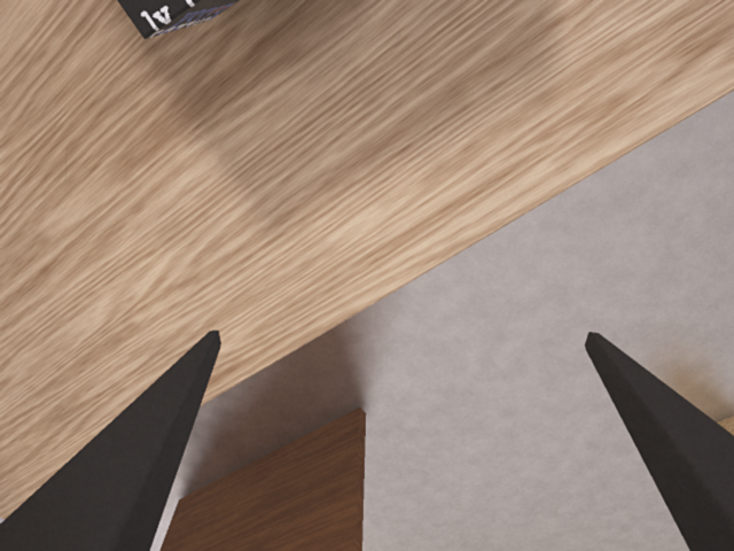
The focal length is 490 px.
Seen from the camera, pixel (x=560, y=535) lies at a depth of 1974 millimetres.
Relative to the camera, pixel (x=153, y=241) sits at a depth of 229 millimetres.
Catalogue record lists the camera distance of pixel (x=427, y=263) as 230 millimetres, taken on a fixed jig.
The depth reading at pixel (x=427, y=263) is 230 millimetres.
